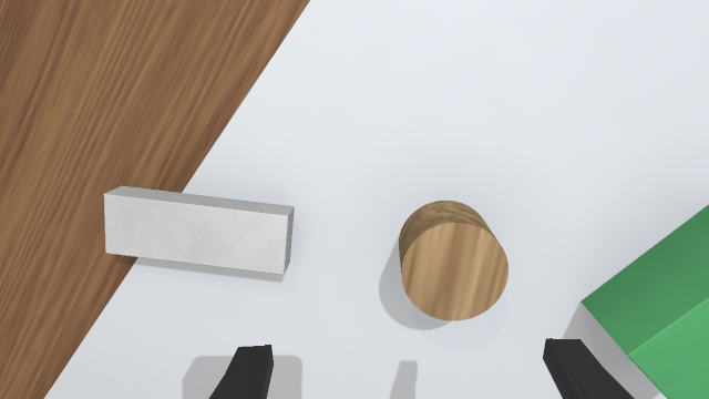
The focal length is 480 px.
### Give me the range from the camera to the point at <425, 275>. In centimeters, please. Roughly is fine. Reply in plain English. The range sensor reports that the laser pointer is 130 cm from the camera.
18 cm or so.

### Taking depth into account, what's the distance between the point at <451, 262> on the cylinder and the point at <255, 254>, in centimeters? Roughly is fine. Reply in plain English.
Somewhere around 8 cm.

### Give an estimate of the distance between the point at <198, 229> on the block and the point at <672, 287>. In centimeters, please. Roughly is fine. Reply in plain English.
Around 19 cm.

